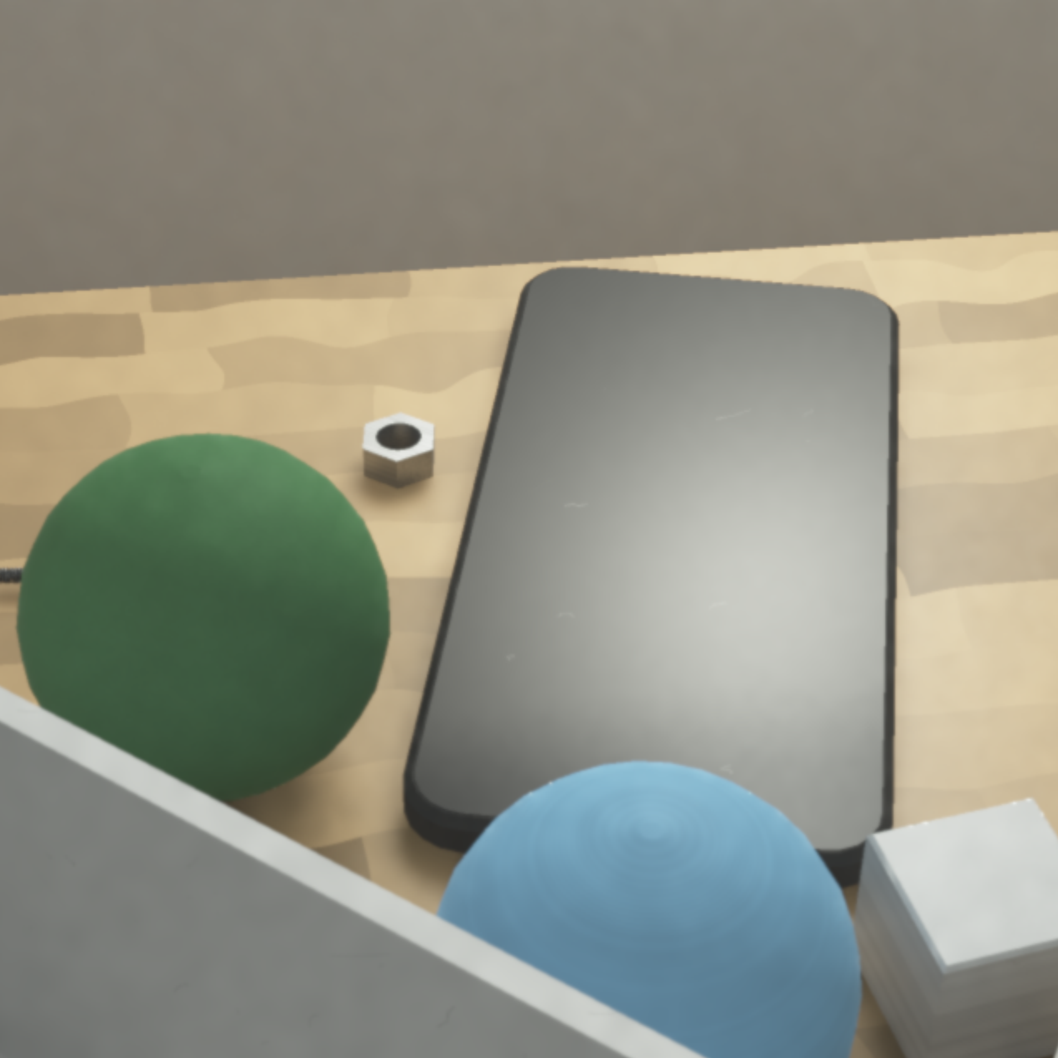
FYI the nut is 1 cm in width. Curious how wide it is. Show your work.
Actual span ≈ 1.0 cm (from the question)
Answer: 1.0 cm
